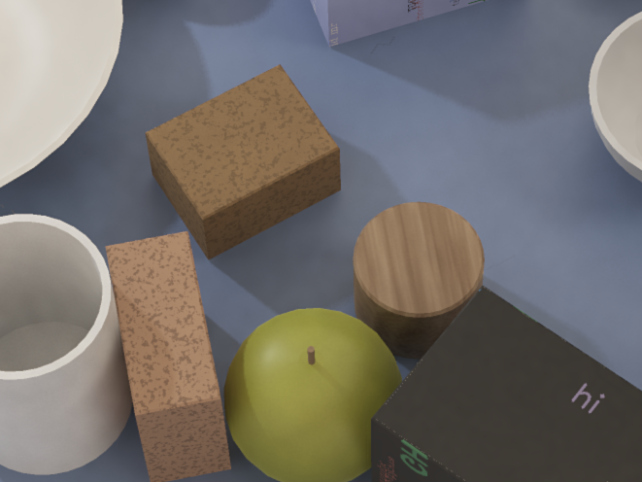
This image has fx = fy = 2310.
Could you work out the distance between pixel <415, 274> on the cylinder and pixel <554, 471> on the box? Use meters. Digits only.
0.116
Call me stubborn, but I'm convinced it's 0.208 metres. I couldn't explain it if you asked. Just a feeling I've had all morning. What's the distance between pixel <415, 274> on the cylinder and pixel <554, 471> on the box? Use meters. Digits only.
0.116
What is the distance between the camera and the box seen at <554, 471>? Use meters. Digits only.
0.784
